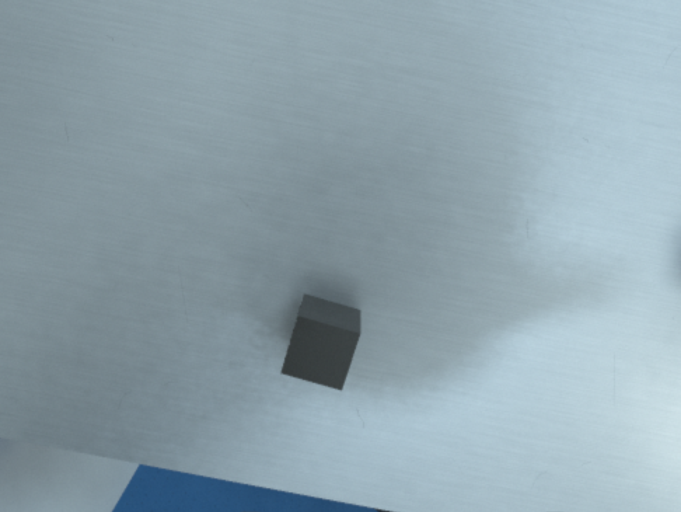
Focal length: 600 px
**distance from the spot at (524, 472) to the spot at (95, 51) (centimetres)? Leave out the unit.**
22.7

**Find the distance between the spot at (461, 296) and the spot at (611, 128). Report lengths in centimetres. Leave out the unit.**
8

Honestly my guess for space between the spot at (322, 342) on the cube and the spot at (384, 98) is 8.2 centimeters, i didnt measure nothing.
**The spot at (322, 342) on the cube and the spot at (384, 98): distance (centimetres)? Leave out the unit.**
8.7

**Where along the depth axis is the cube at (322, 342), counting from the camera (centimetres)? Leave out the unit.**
20.9

